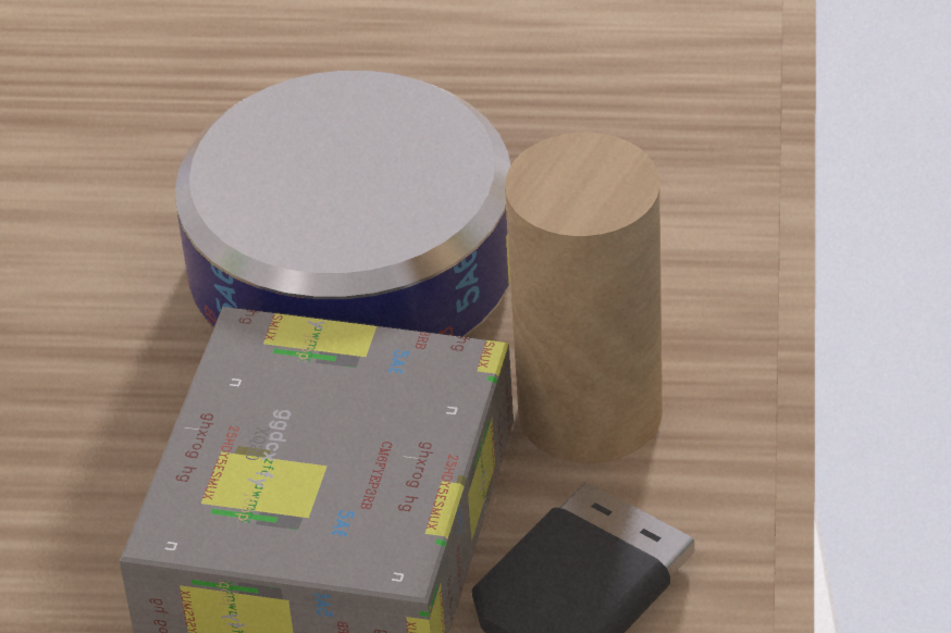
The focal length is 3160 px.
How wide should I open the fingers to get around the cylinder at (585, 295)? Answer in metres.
0.035 m

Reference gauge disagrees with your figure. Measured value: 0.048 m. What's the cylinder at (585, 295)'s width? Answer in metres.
0.048 m

